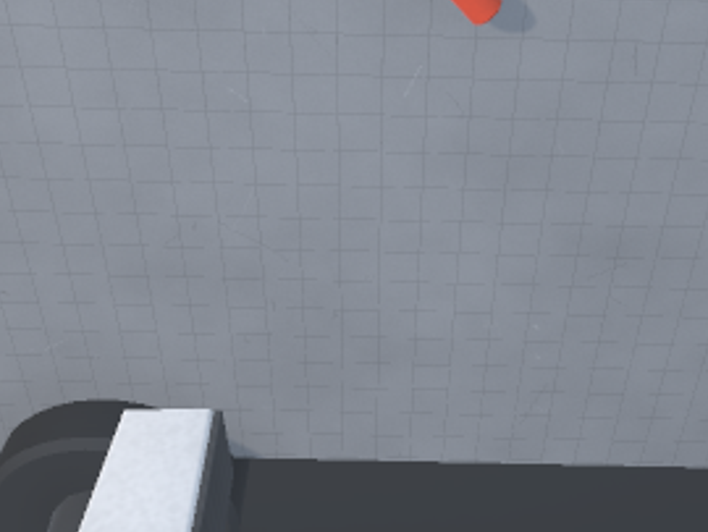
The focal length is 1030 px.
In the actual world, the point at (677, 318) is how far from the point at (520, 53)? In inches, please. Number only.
4.3
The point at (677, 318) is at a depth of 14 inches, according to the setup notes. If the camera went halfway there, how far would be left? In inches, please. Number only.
7
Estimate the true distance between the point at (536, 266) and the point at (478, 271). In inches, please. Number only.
0.8
